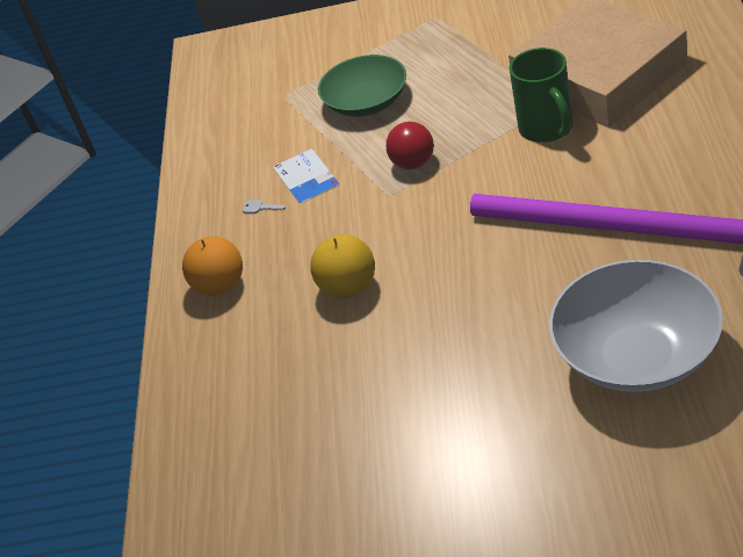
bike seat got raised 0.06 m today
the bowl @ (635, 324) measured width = 0.16 m
